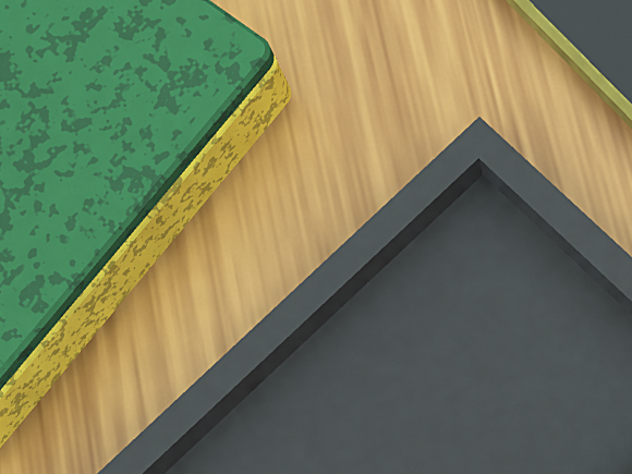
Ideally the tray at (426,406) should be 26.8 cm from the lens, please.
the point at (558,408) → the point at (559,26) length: 8.2 cm
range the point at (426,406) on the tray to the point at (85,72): 10.1 cm
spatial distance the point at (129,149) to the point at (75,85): 2 cm
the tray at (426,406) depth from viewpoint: 33.2 cm
